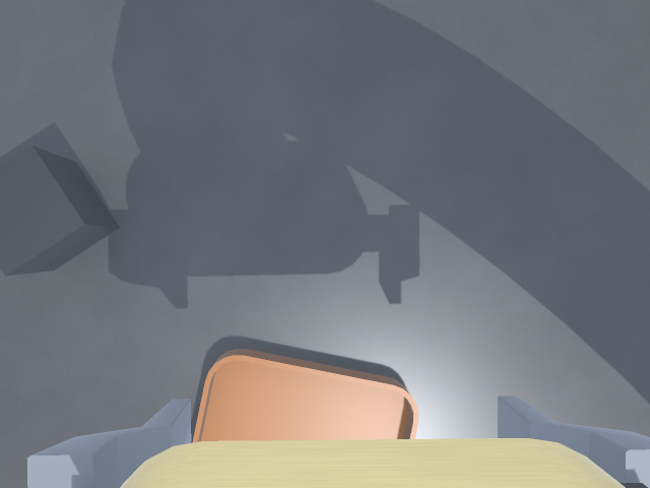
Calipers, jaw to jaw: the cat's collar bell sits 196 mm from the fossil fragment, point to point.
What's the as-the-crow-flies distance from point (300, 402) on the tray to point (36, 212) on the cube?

~136 mm

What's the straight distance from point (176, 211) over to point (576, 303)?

~192 mm

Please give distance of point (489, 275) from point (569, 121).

~82 mm

